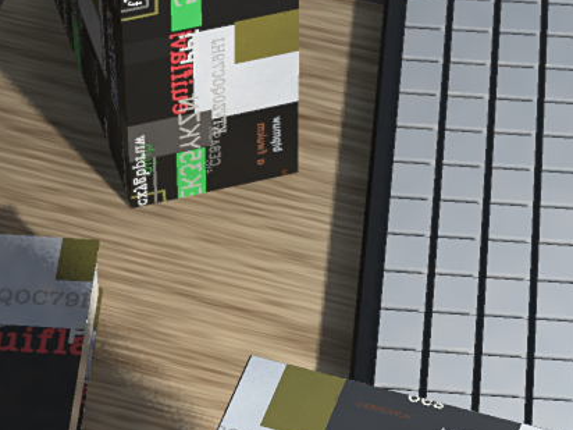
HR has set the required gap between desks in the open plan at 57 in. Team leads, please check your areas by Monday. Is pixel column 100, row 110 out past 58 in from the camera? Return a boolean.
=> False
